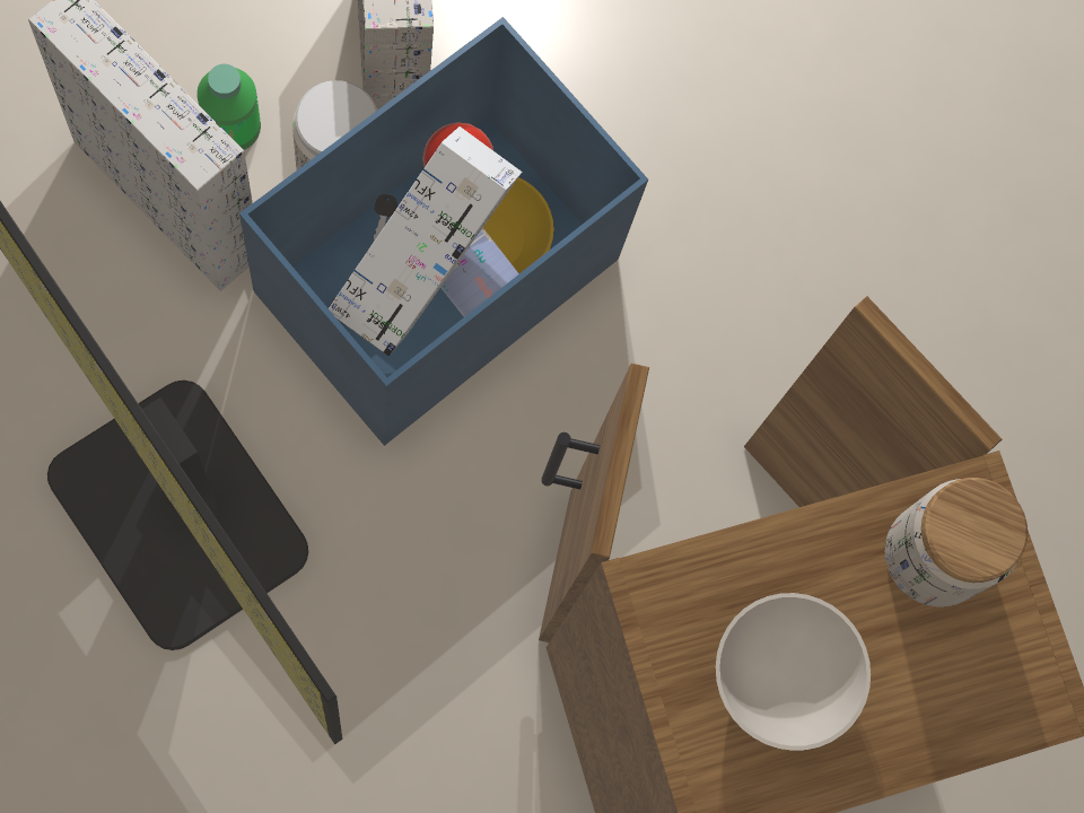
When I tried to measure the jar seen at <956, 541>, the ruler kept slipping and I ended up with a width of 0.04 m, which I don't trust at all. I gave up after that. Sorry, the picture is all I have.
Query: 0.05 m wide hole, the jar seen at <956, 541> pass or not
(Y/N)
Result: N
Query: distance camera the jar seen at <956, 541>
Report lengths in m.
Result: 1.34 m, roughly.
